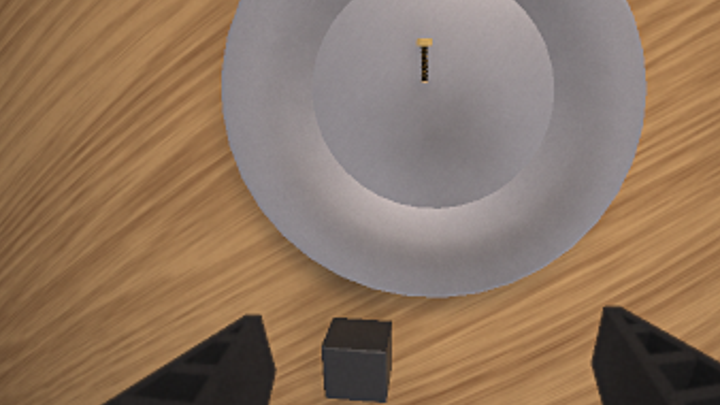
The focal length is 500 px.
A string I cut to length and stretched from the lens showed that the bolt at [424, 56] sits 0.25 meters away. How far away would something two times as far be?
0.5 meters.
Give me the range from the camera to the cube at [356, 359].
0.272 meters.
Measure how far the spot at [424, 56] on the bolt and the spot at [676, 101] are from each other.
0.146 meters.
